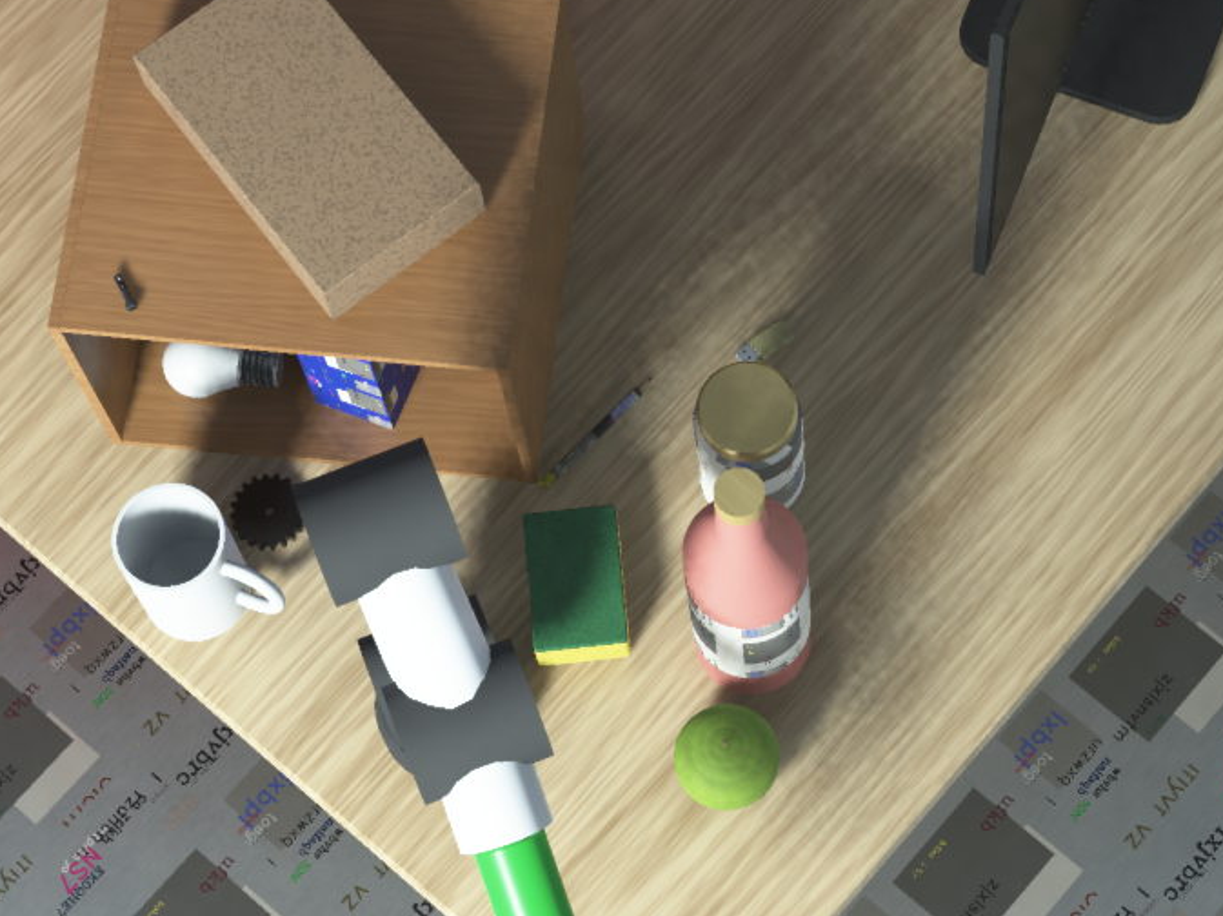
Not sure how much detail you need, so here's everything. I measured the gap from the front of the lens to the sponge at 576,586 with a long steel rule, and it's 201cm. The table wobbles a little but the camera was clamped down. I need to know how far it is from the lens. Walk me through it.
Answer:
Distance from the camera = 201.0 cm (as stated)
No estimate is needed, so the answer is 201.0 cm.
